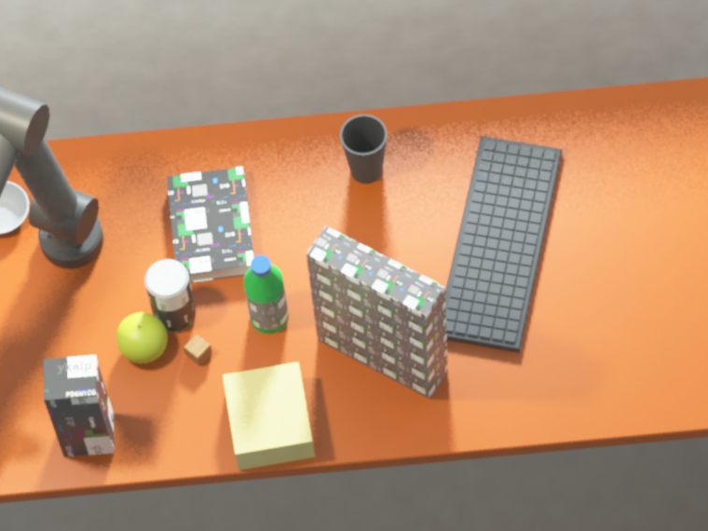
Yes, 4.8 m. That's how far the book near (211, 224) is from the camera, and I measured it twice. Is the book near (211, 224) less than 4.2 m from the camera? no
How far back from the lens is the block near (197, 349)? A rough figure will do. 4.7 m
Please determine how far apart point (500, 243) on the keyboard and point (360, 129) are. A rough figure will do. 0.3 m
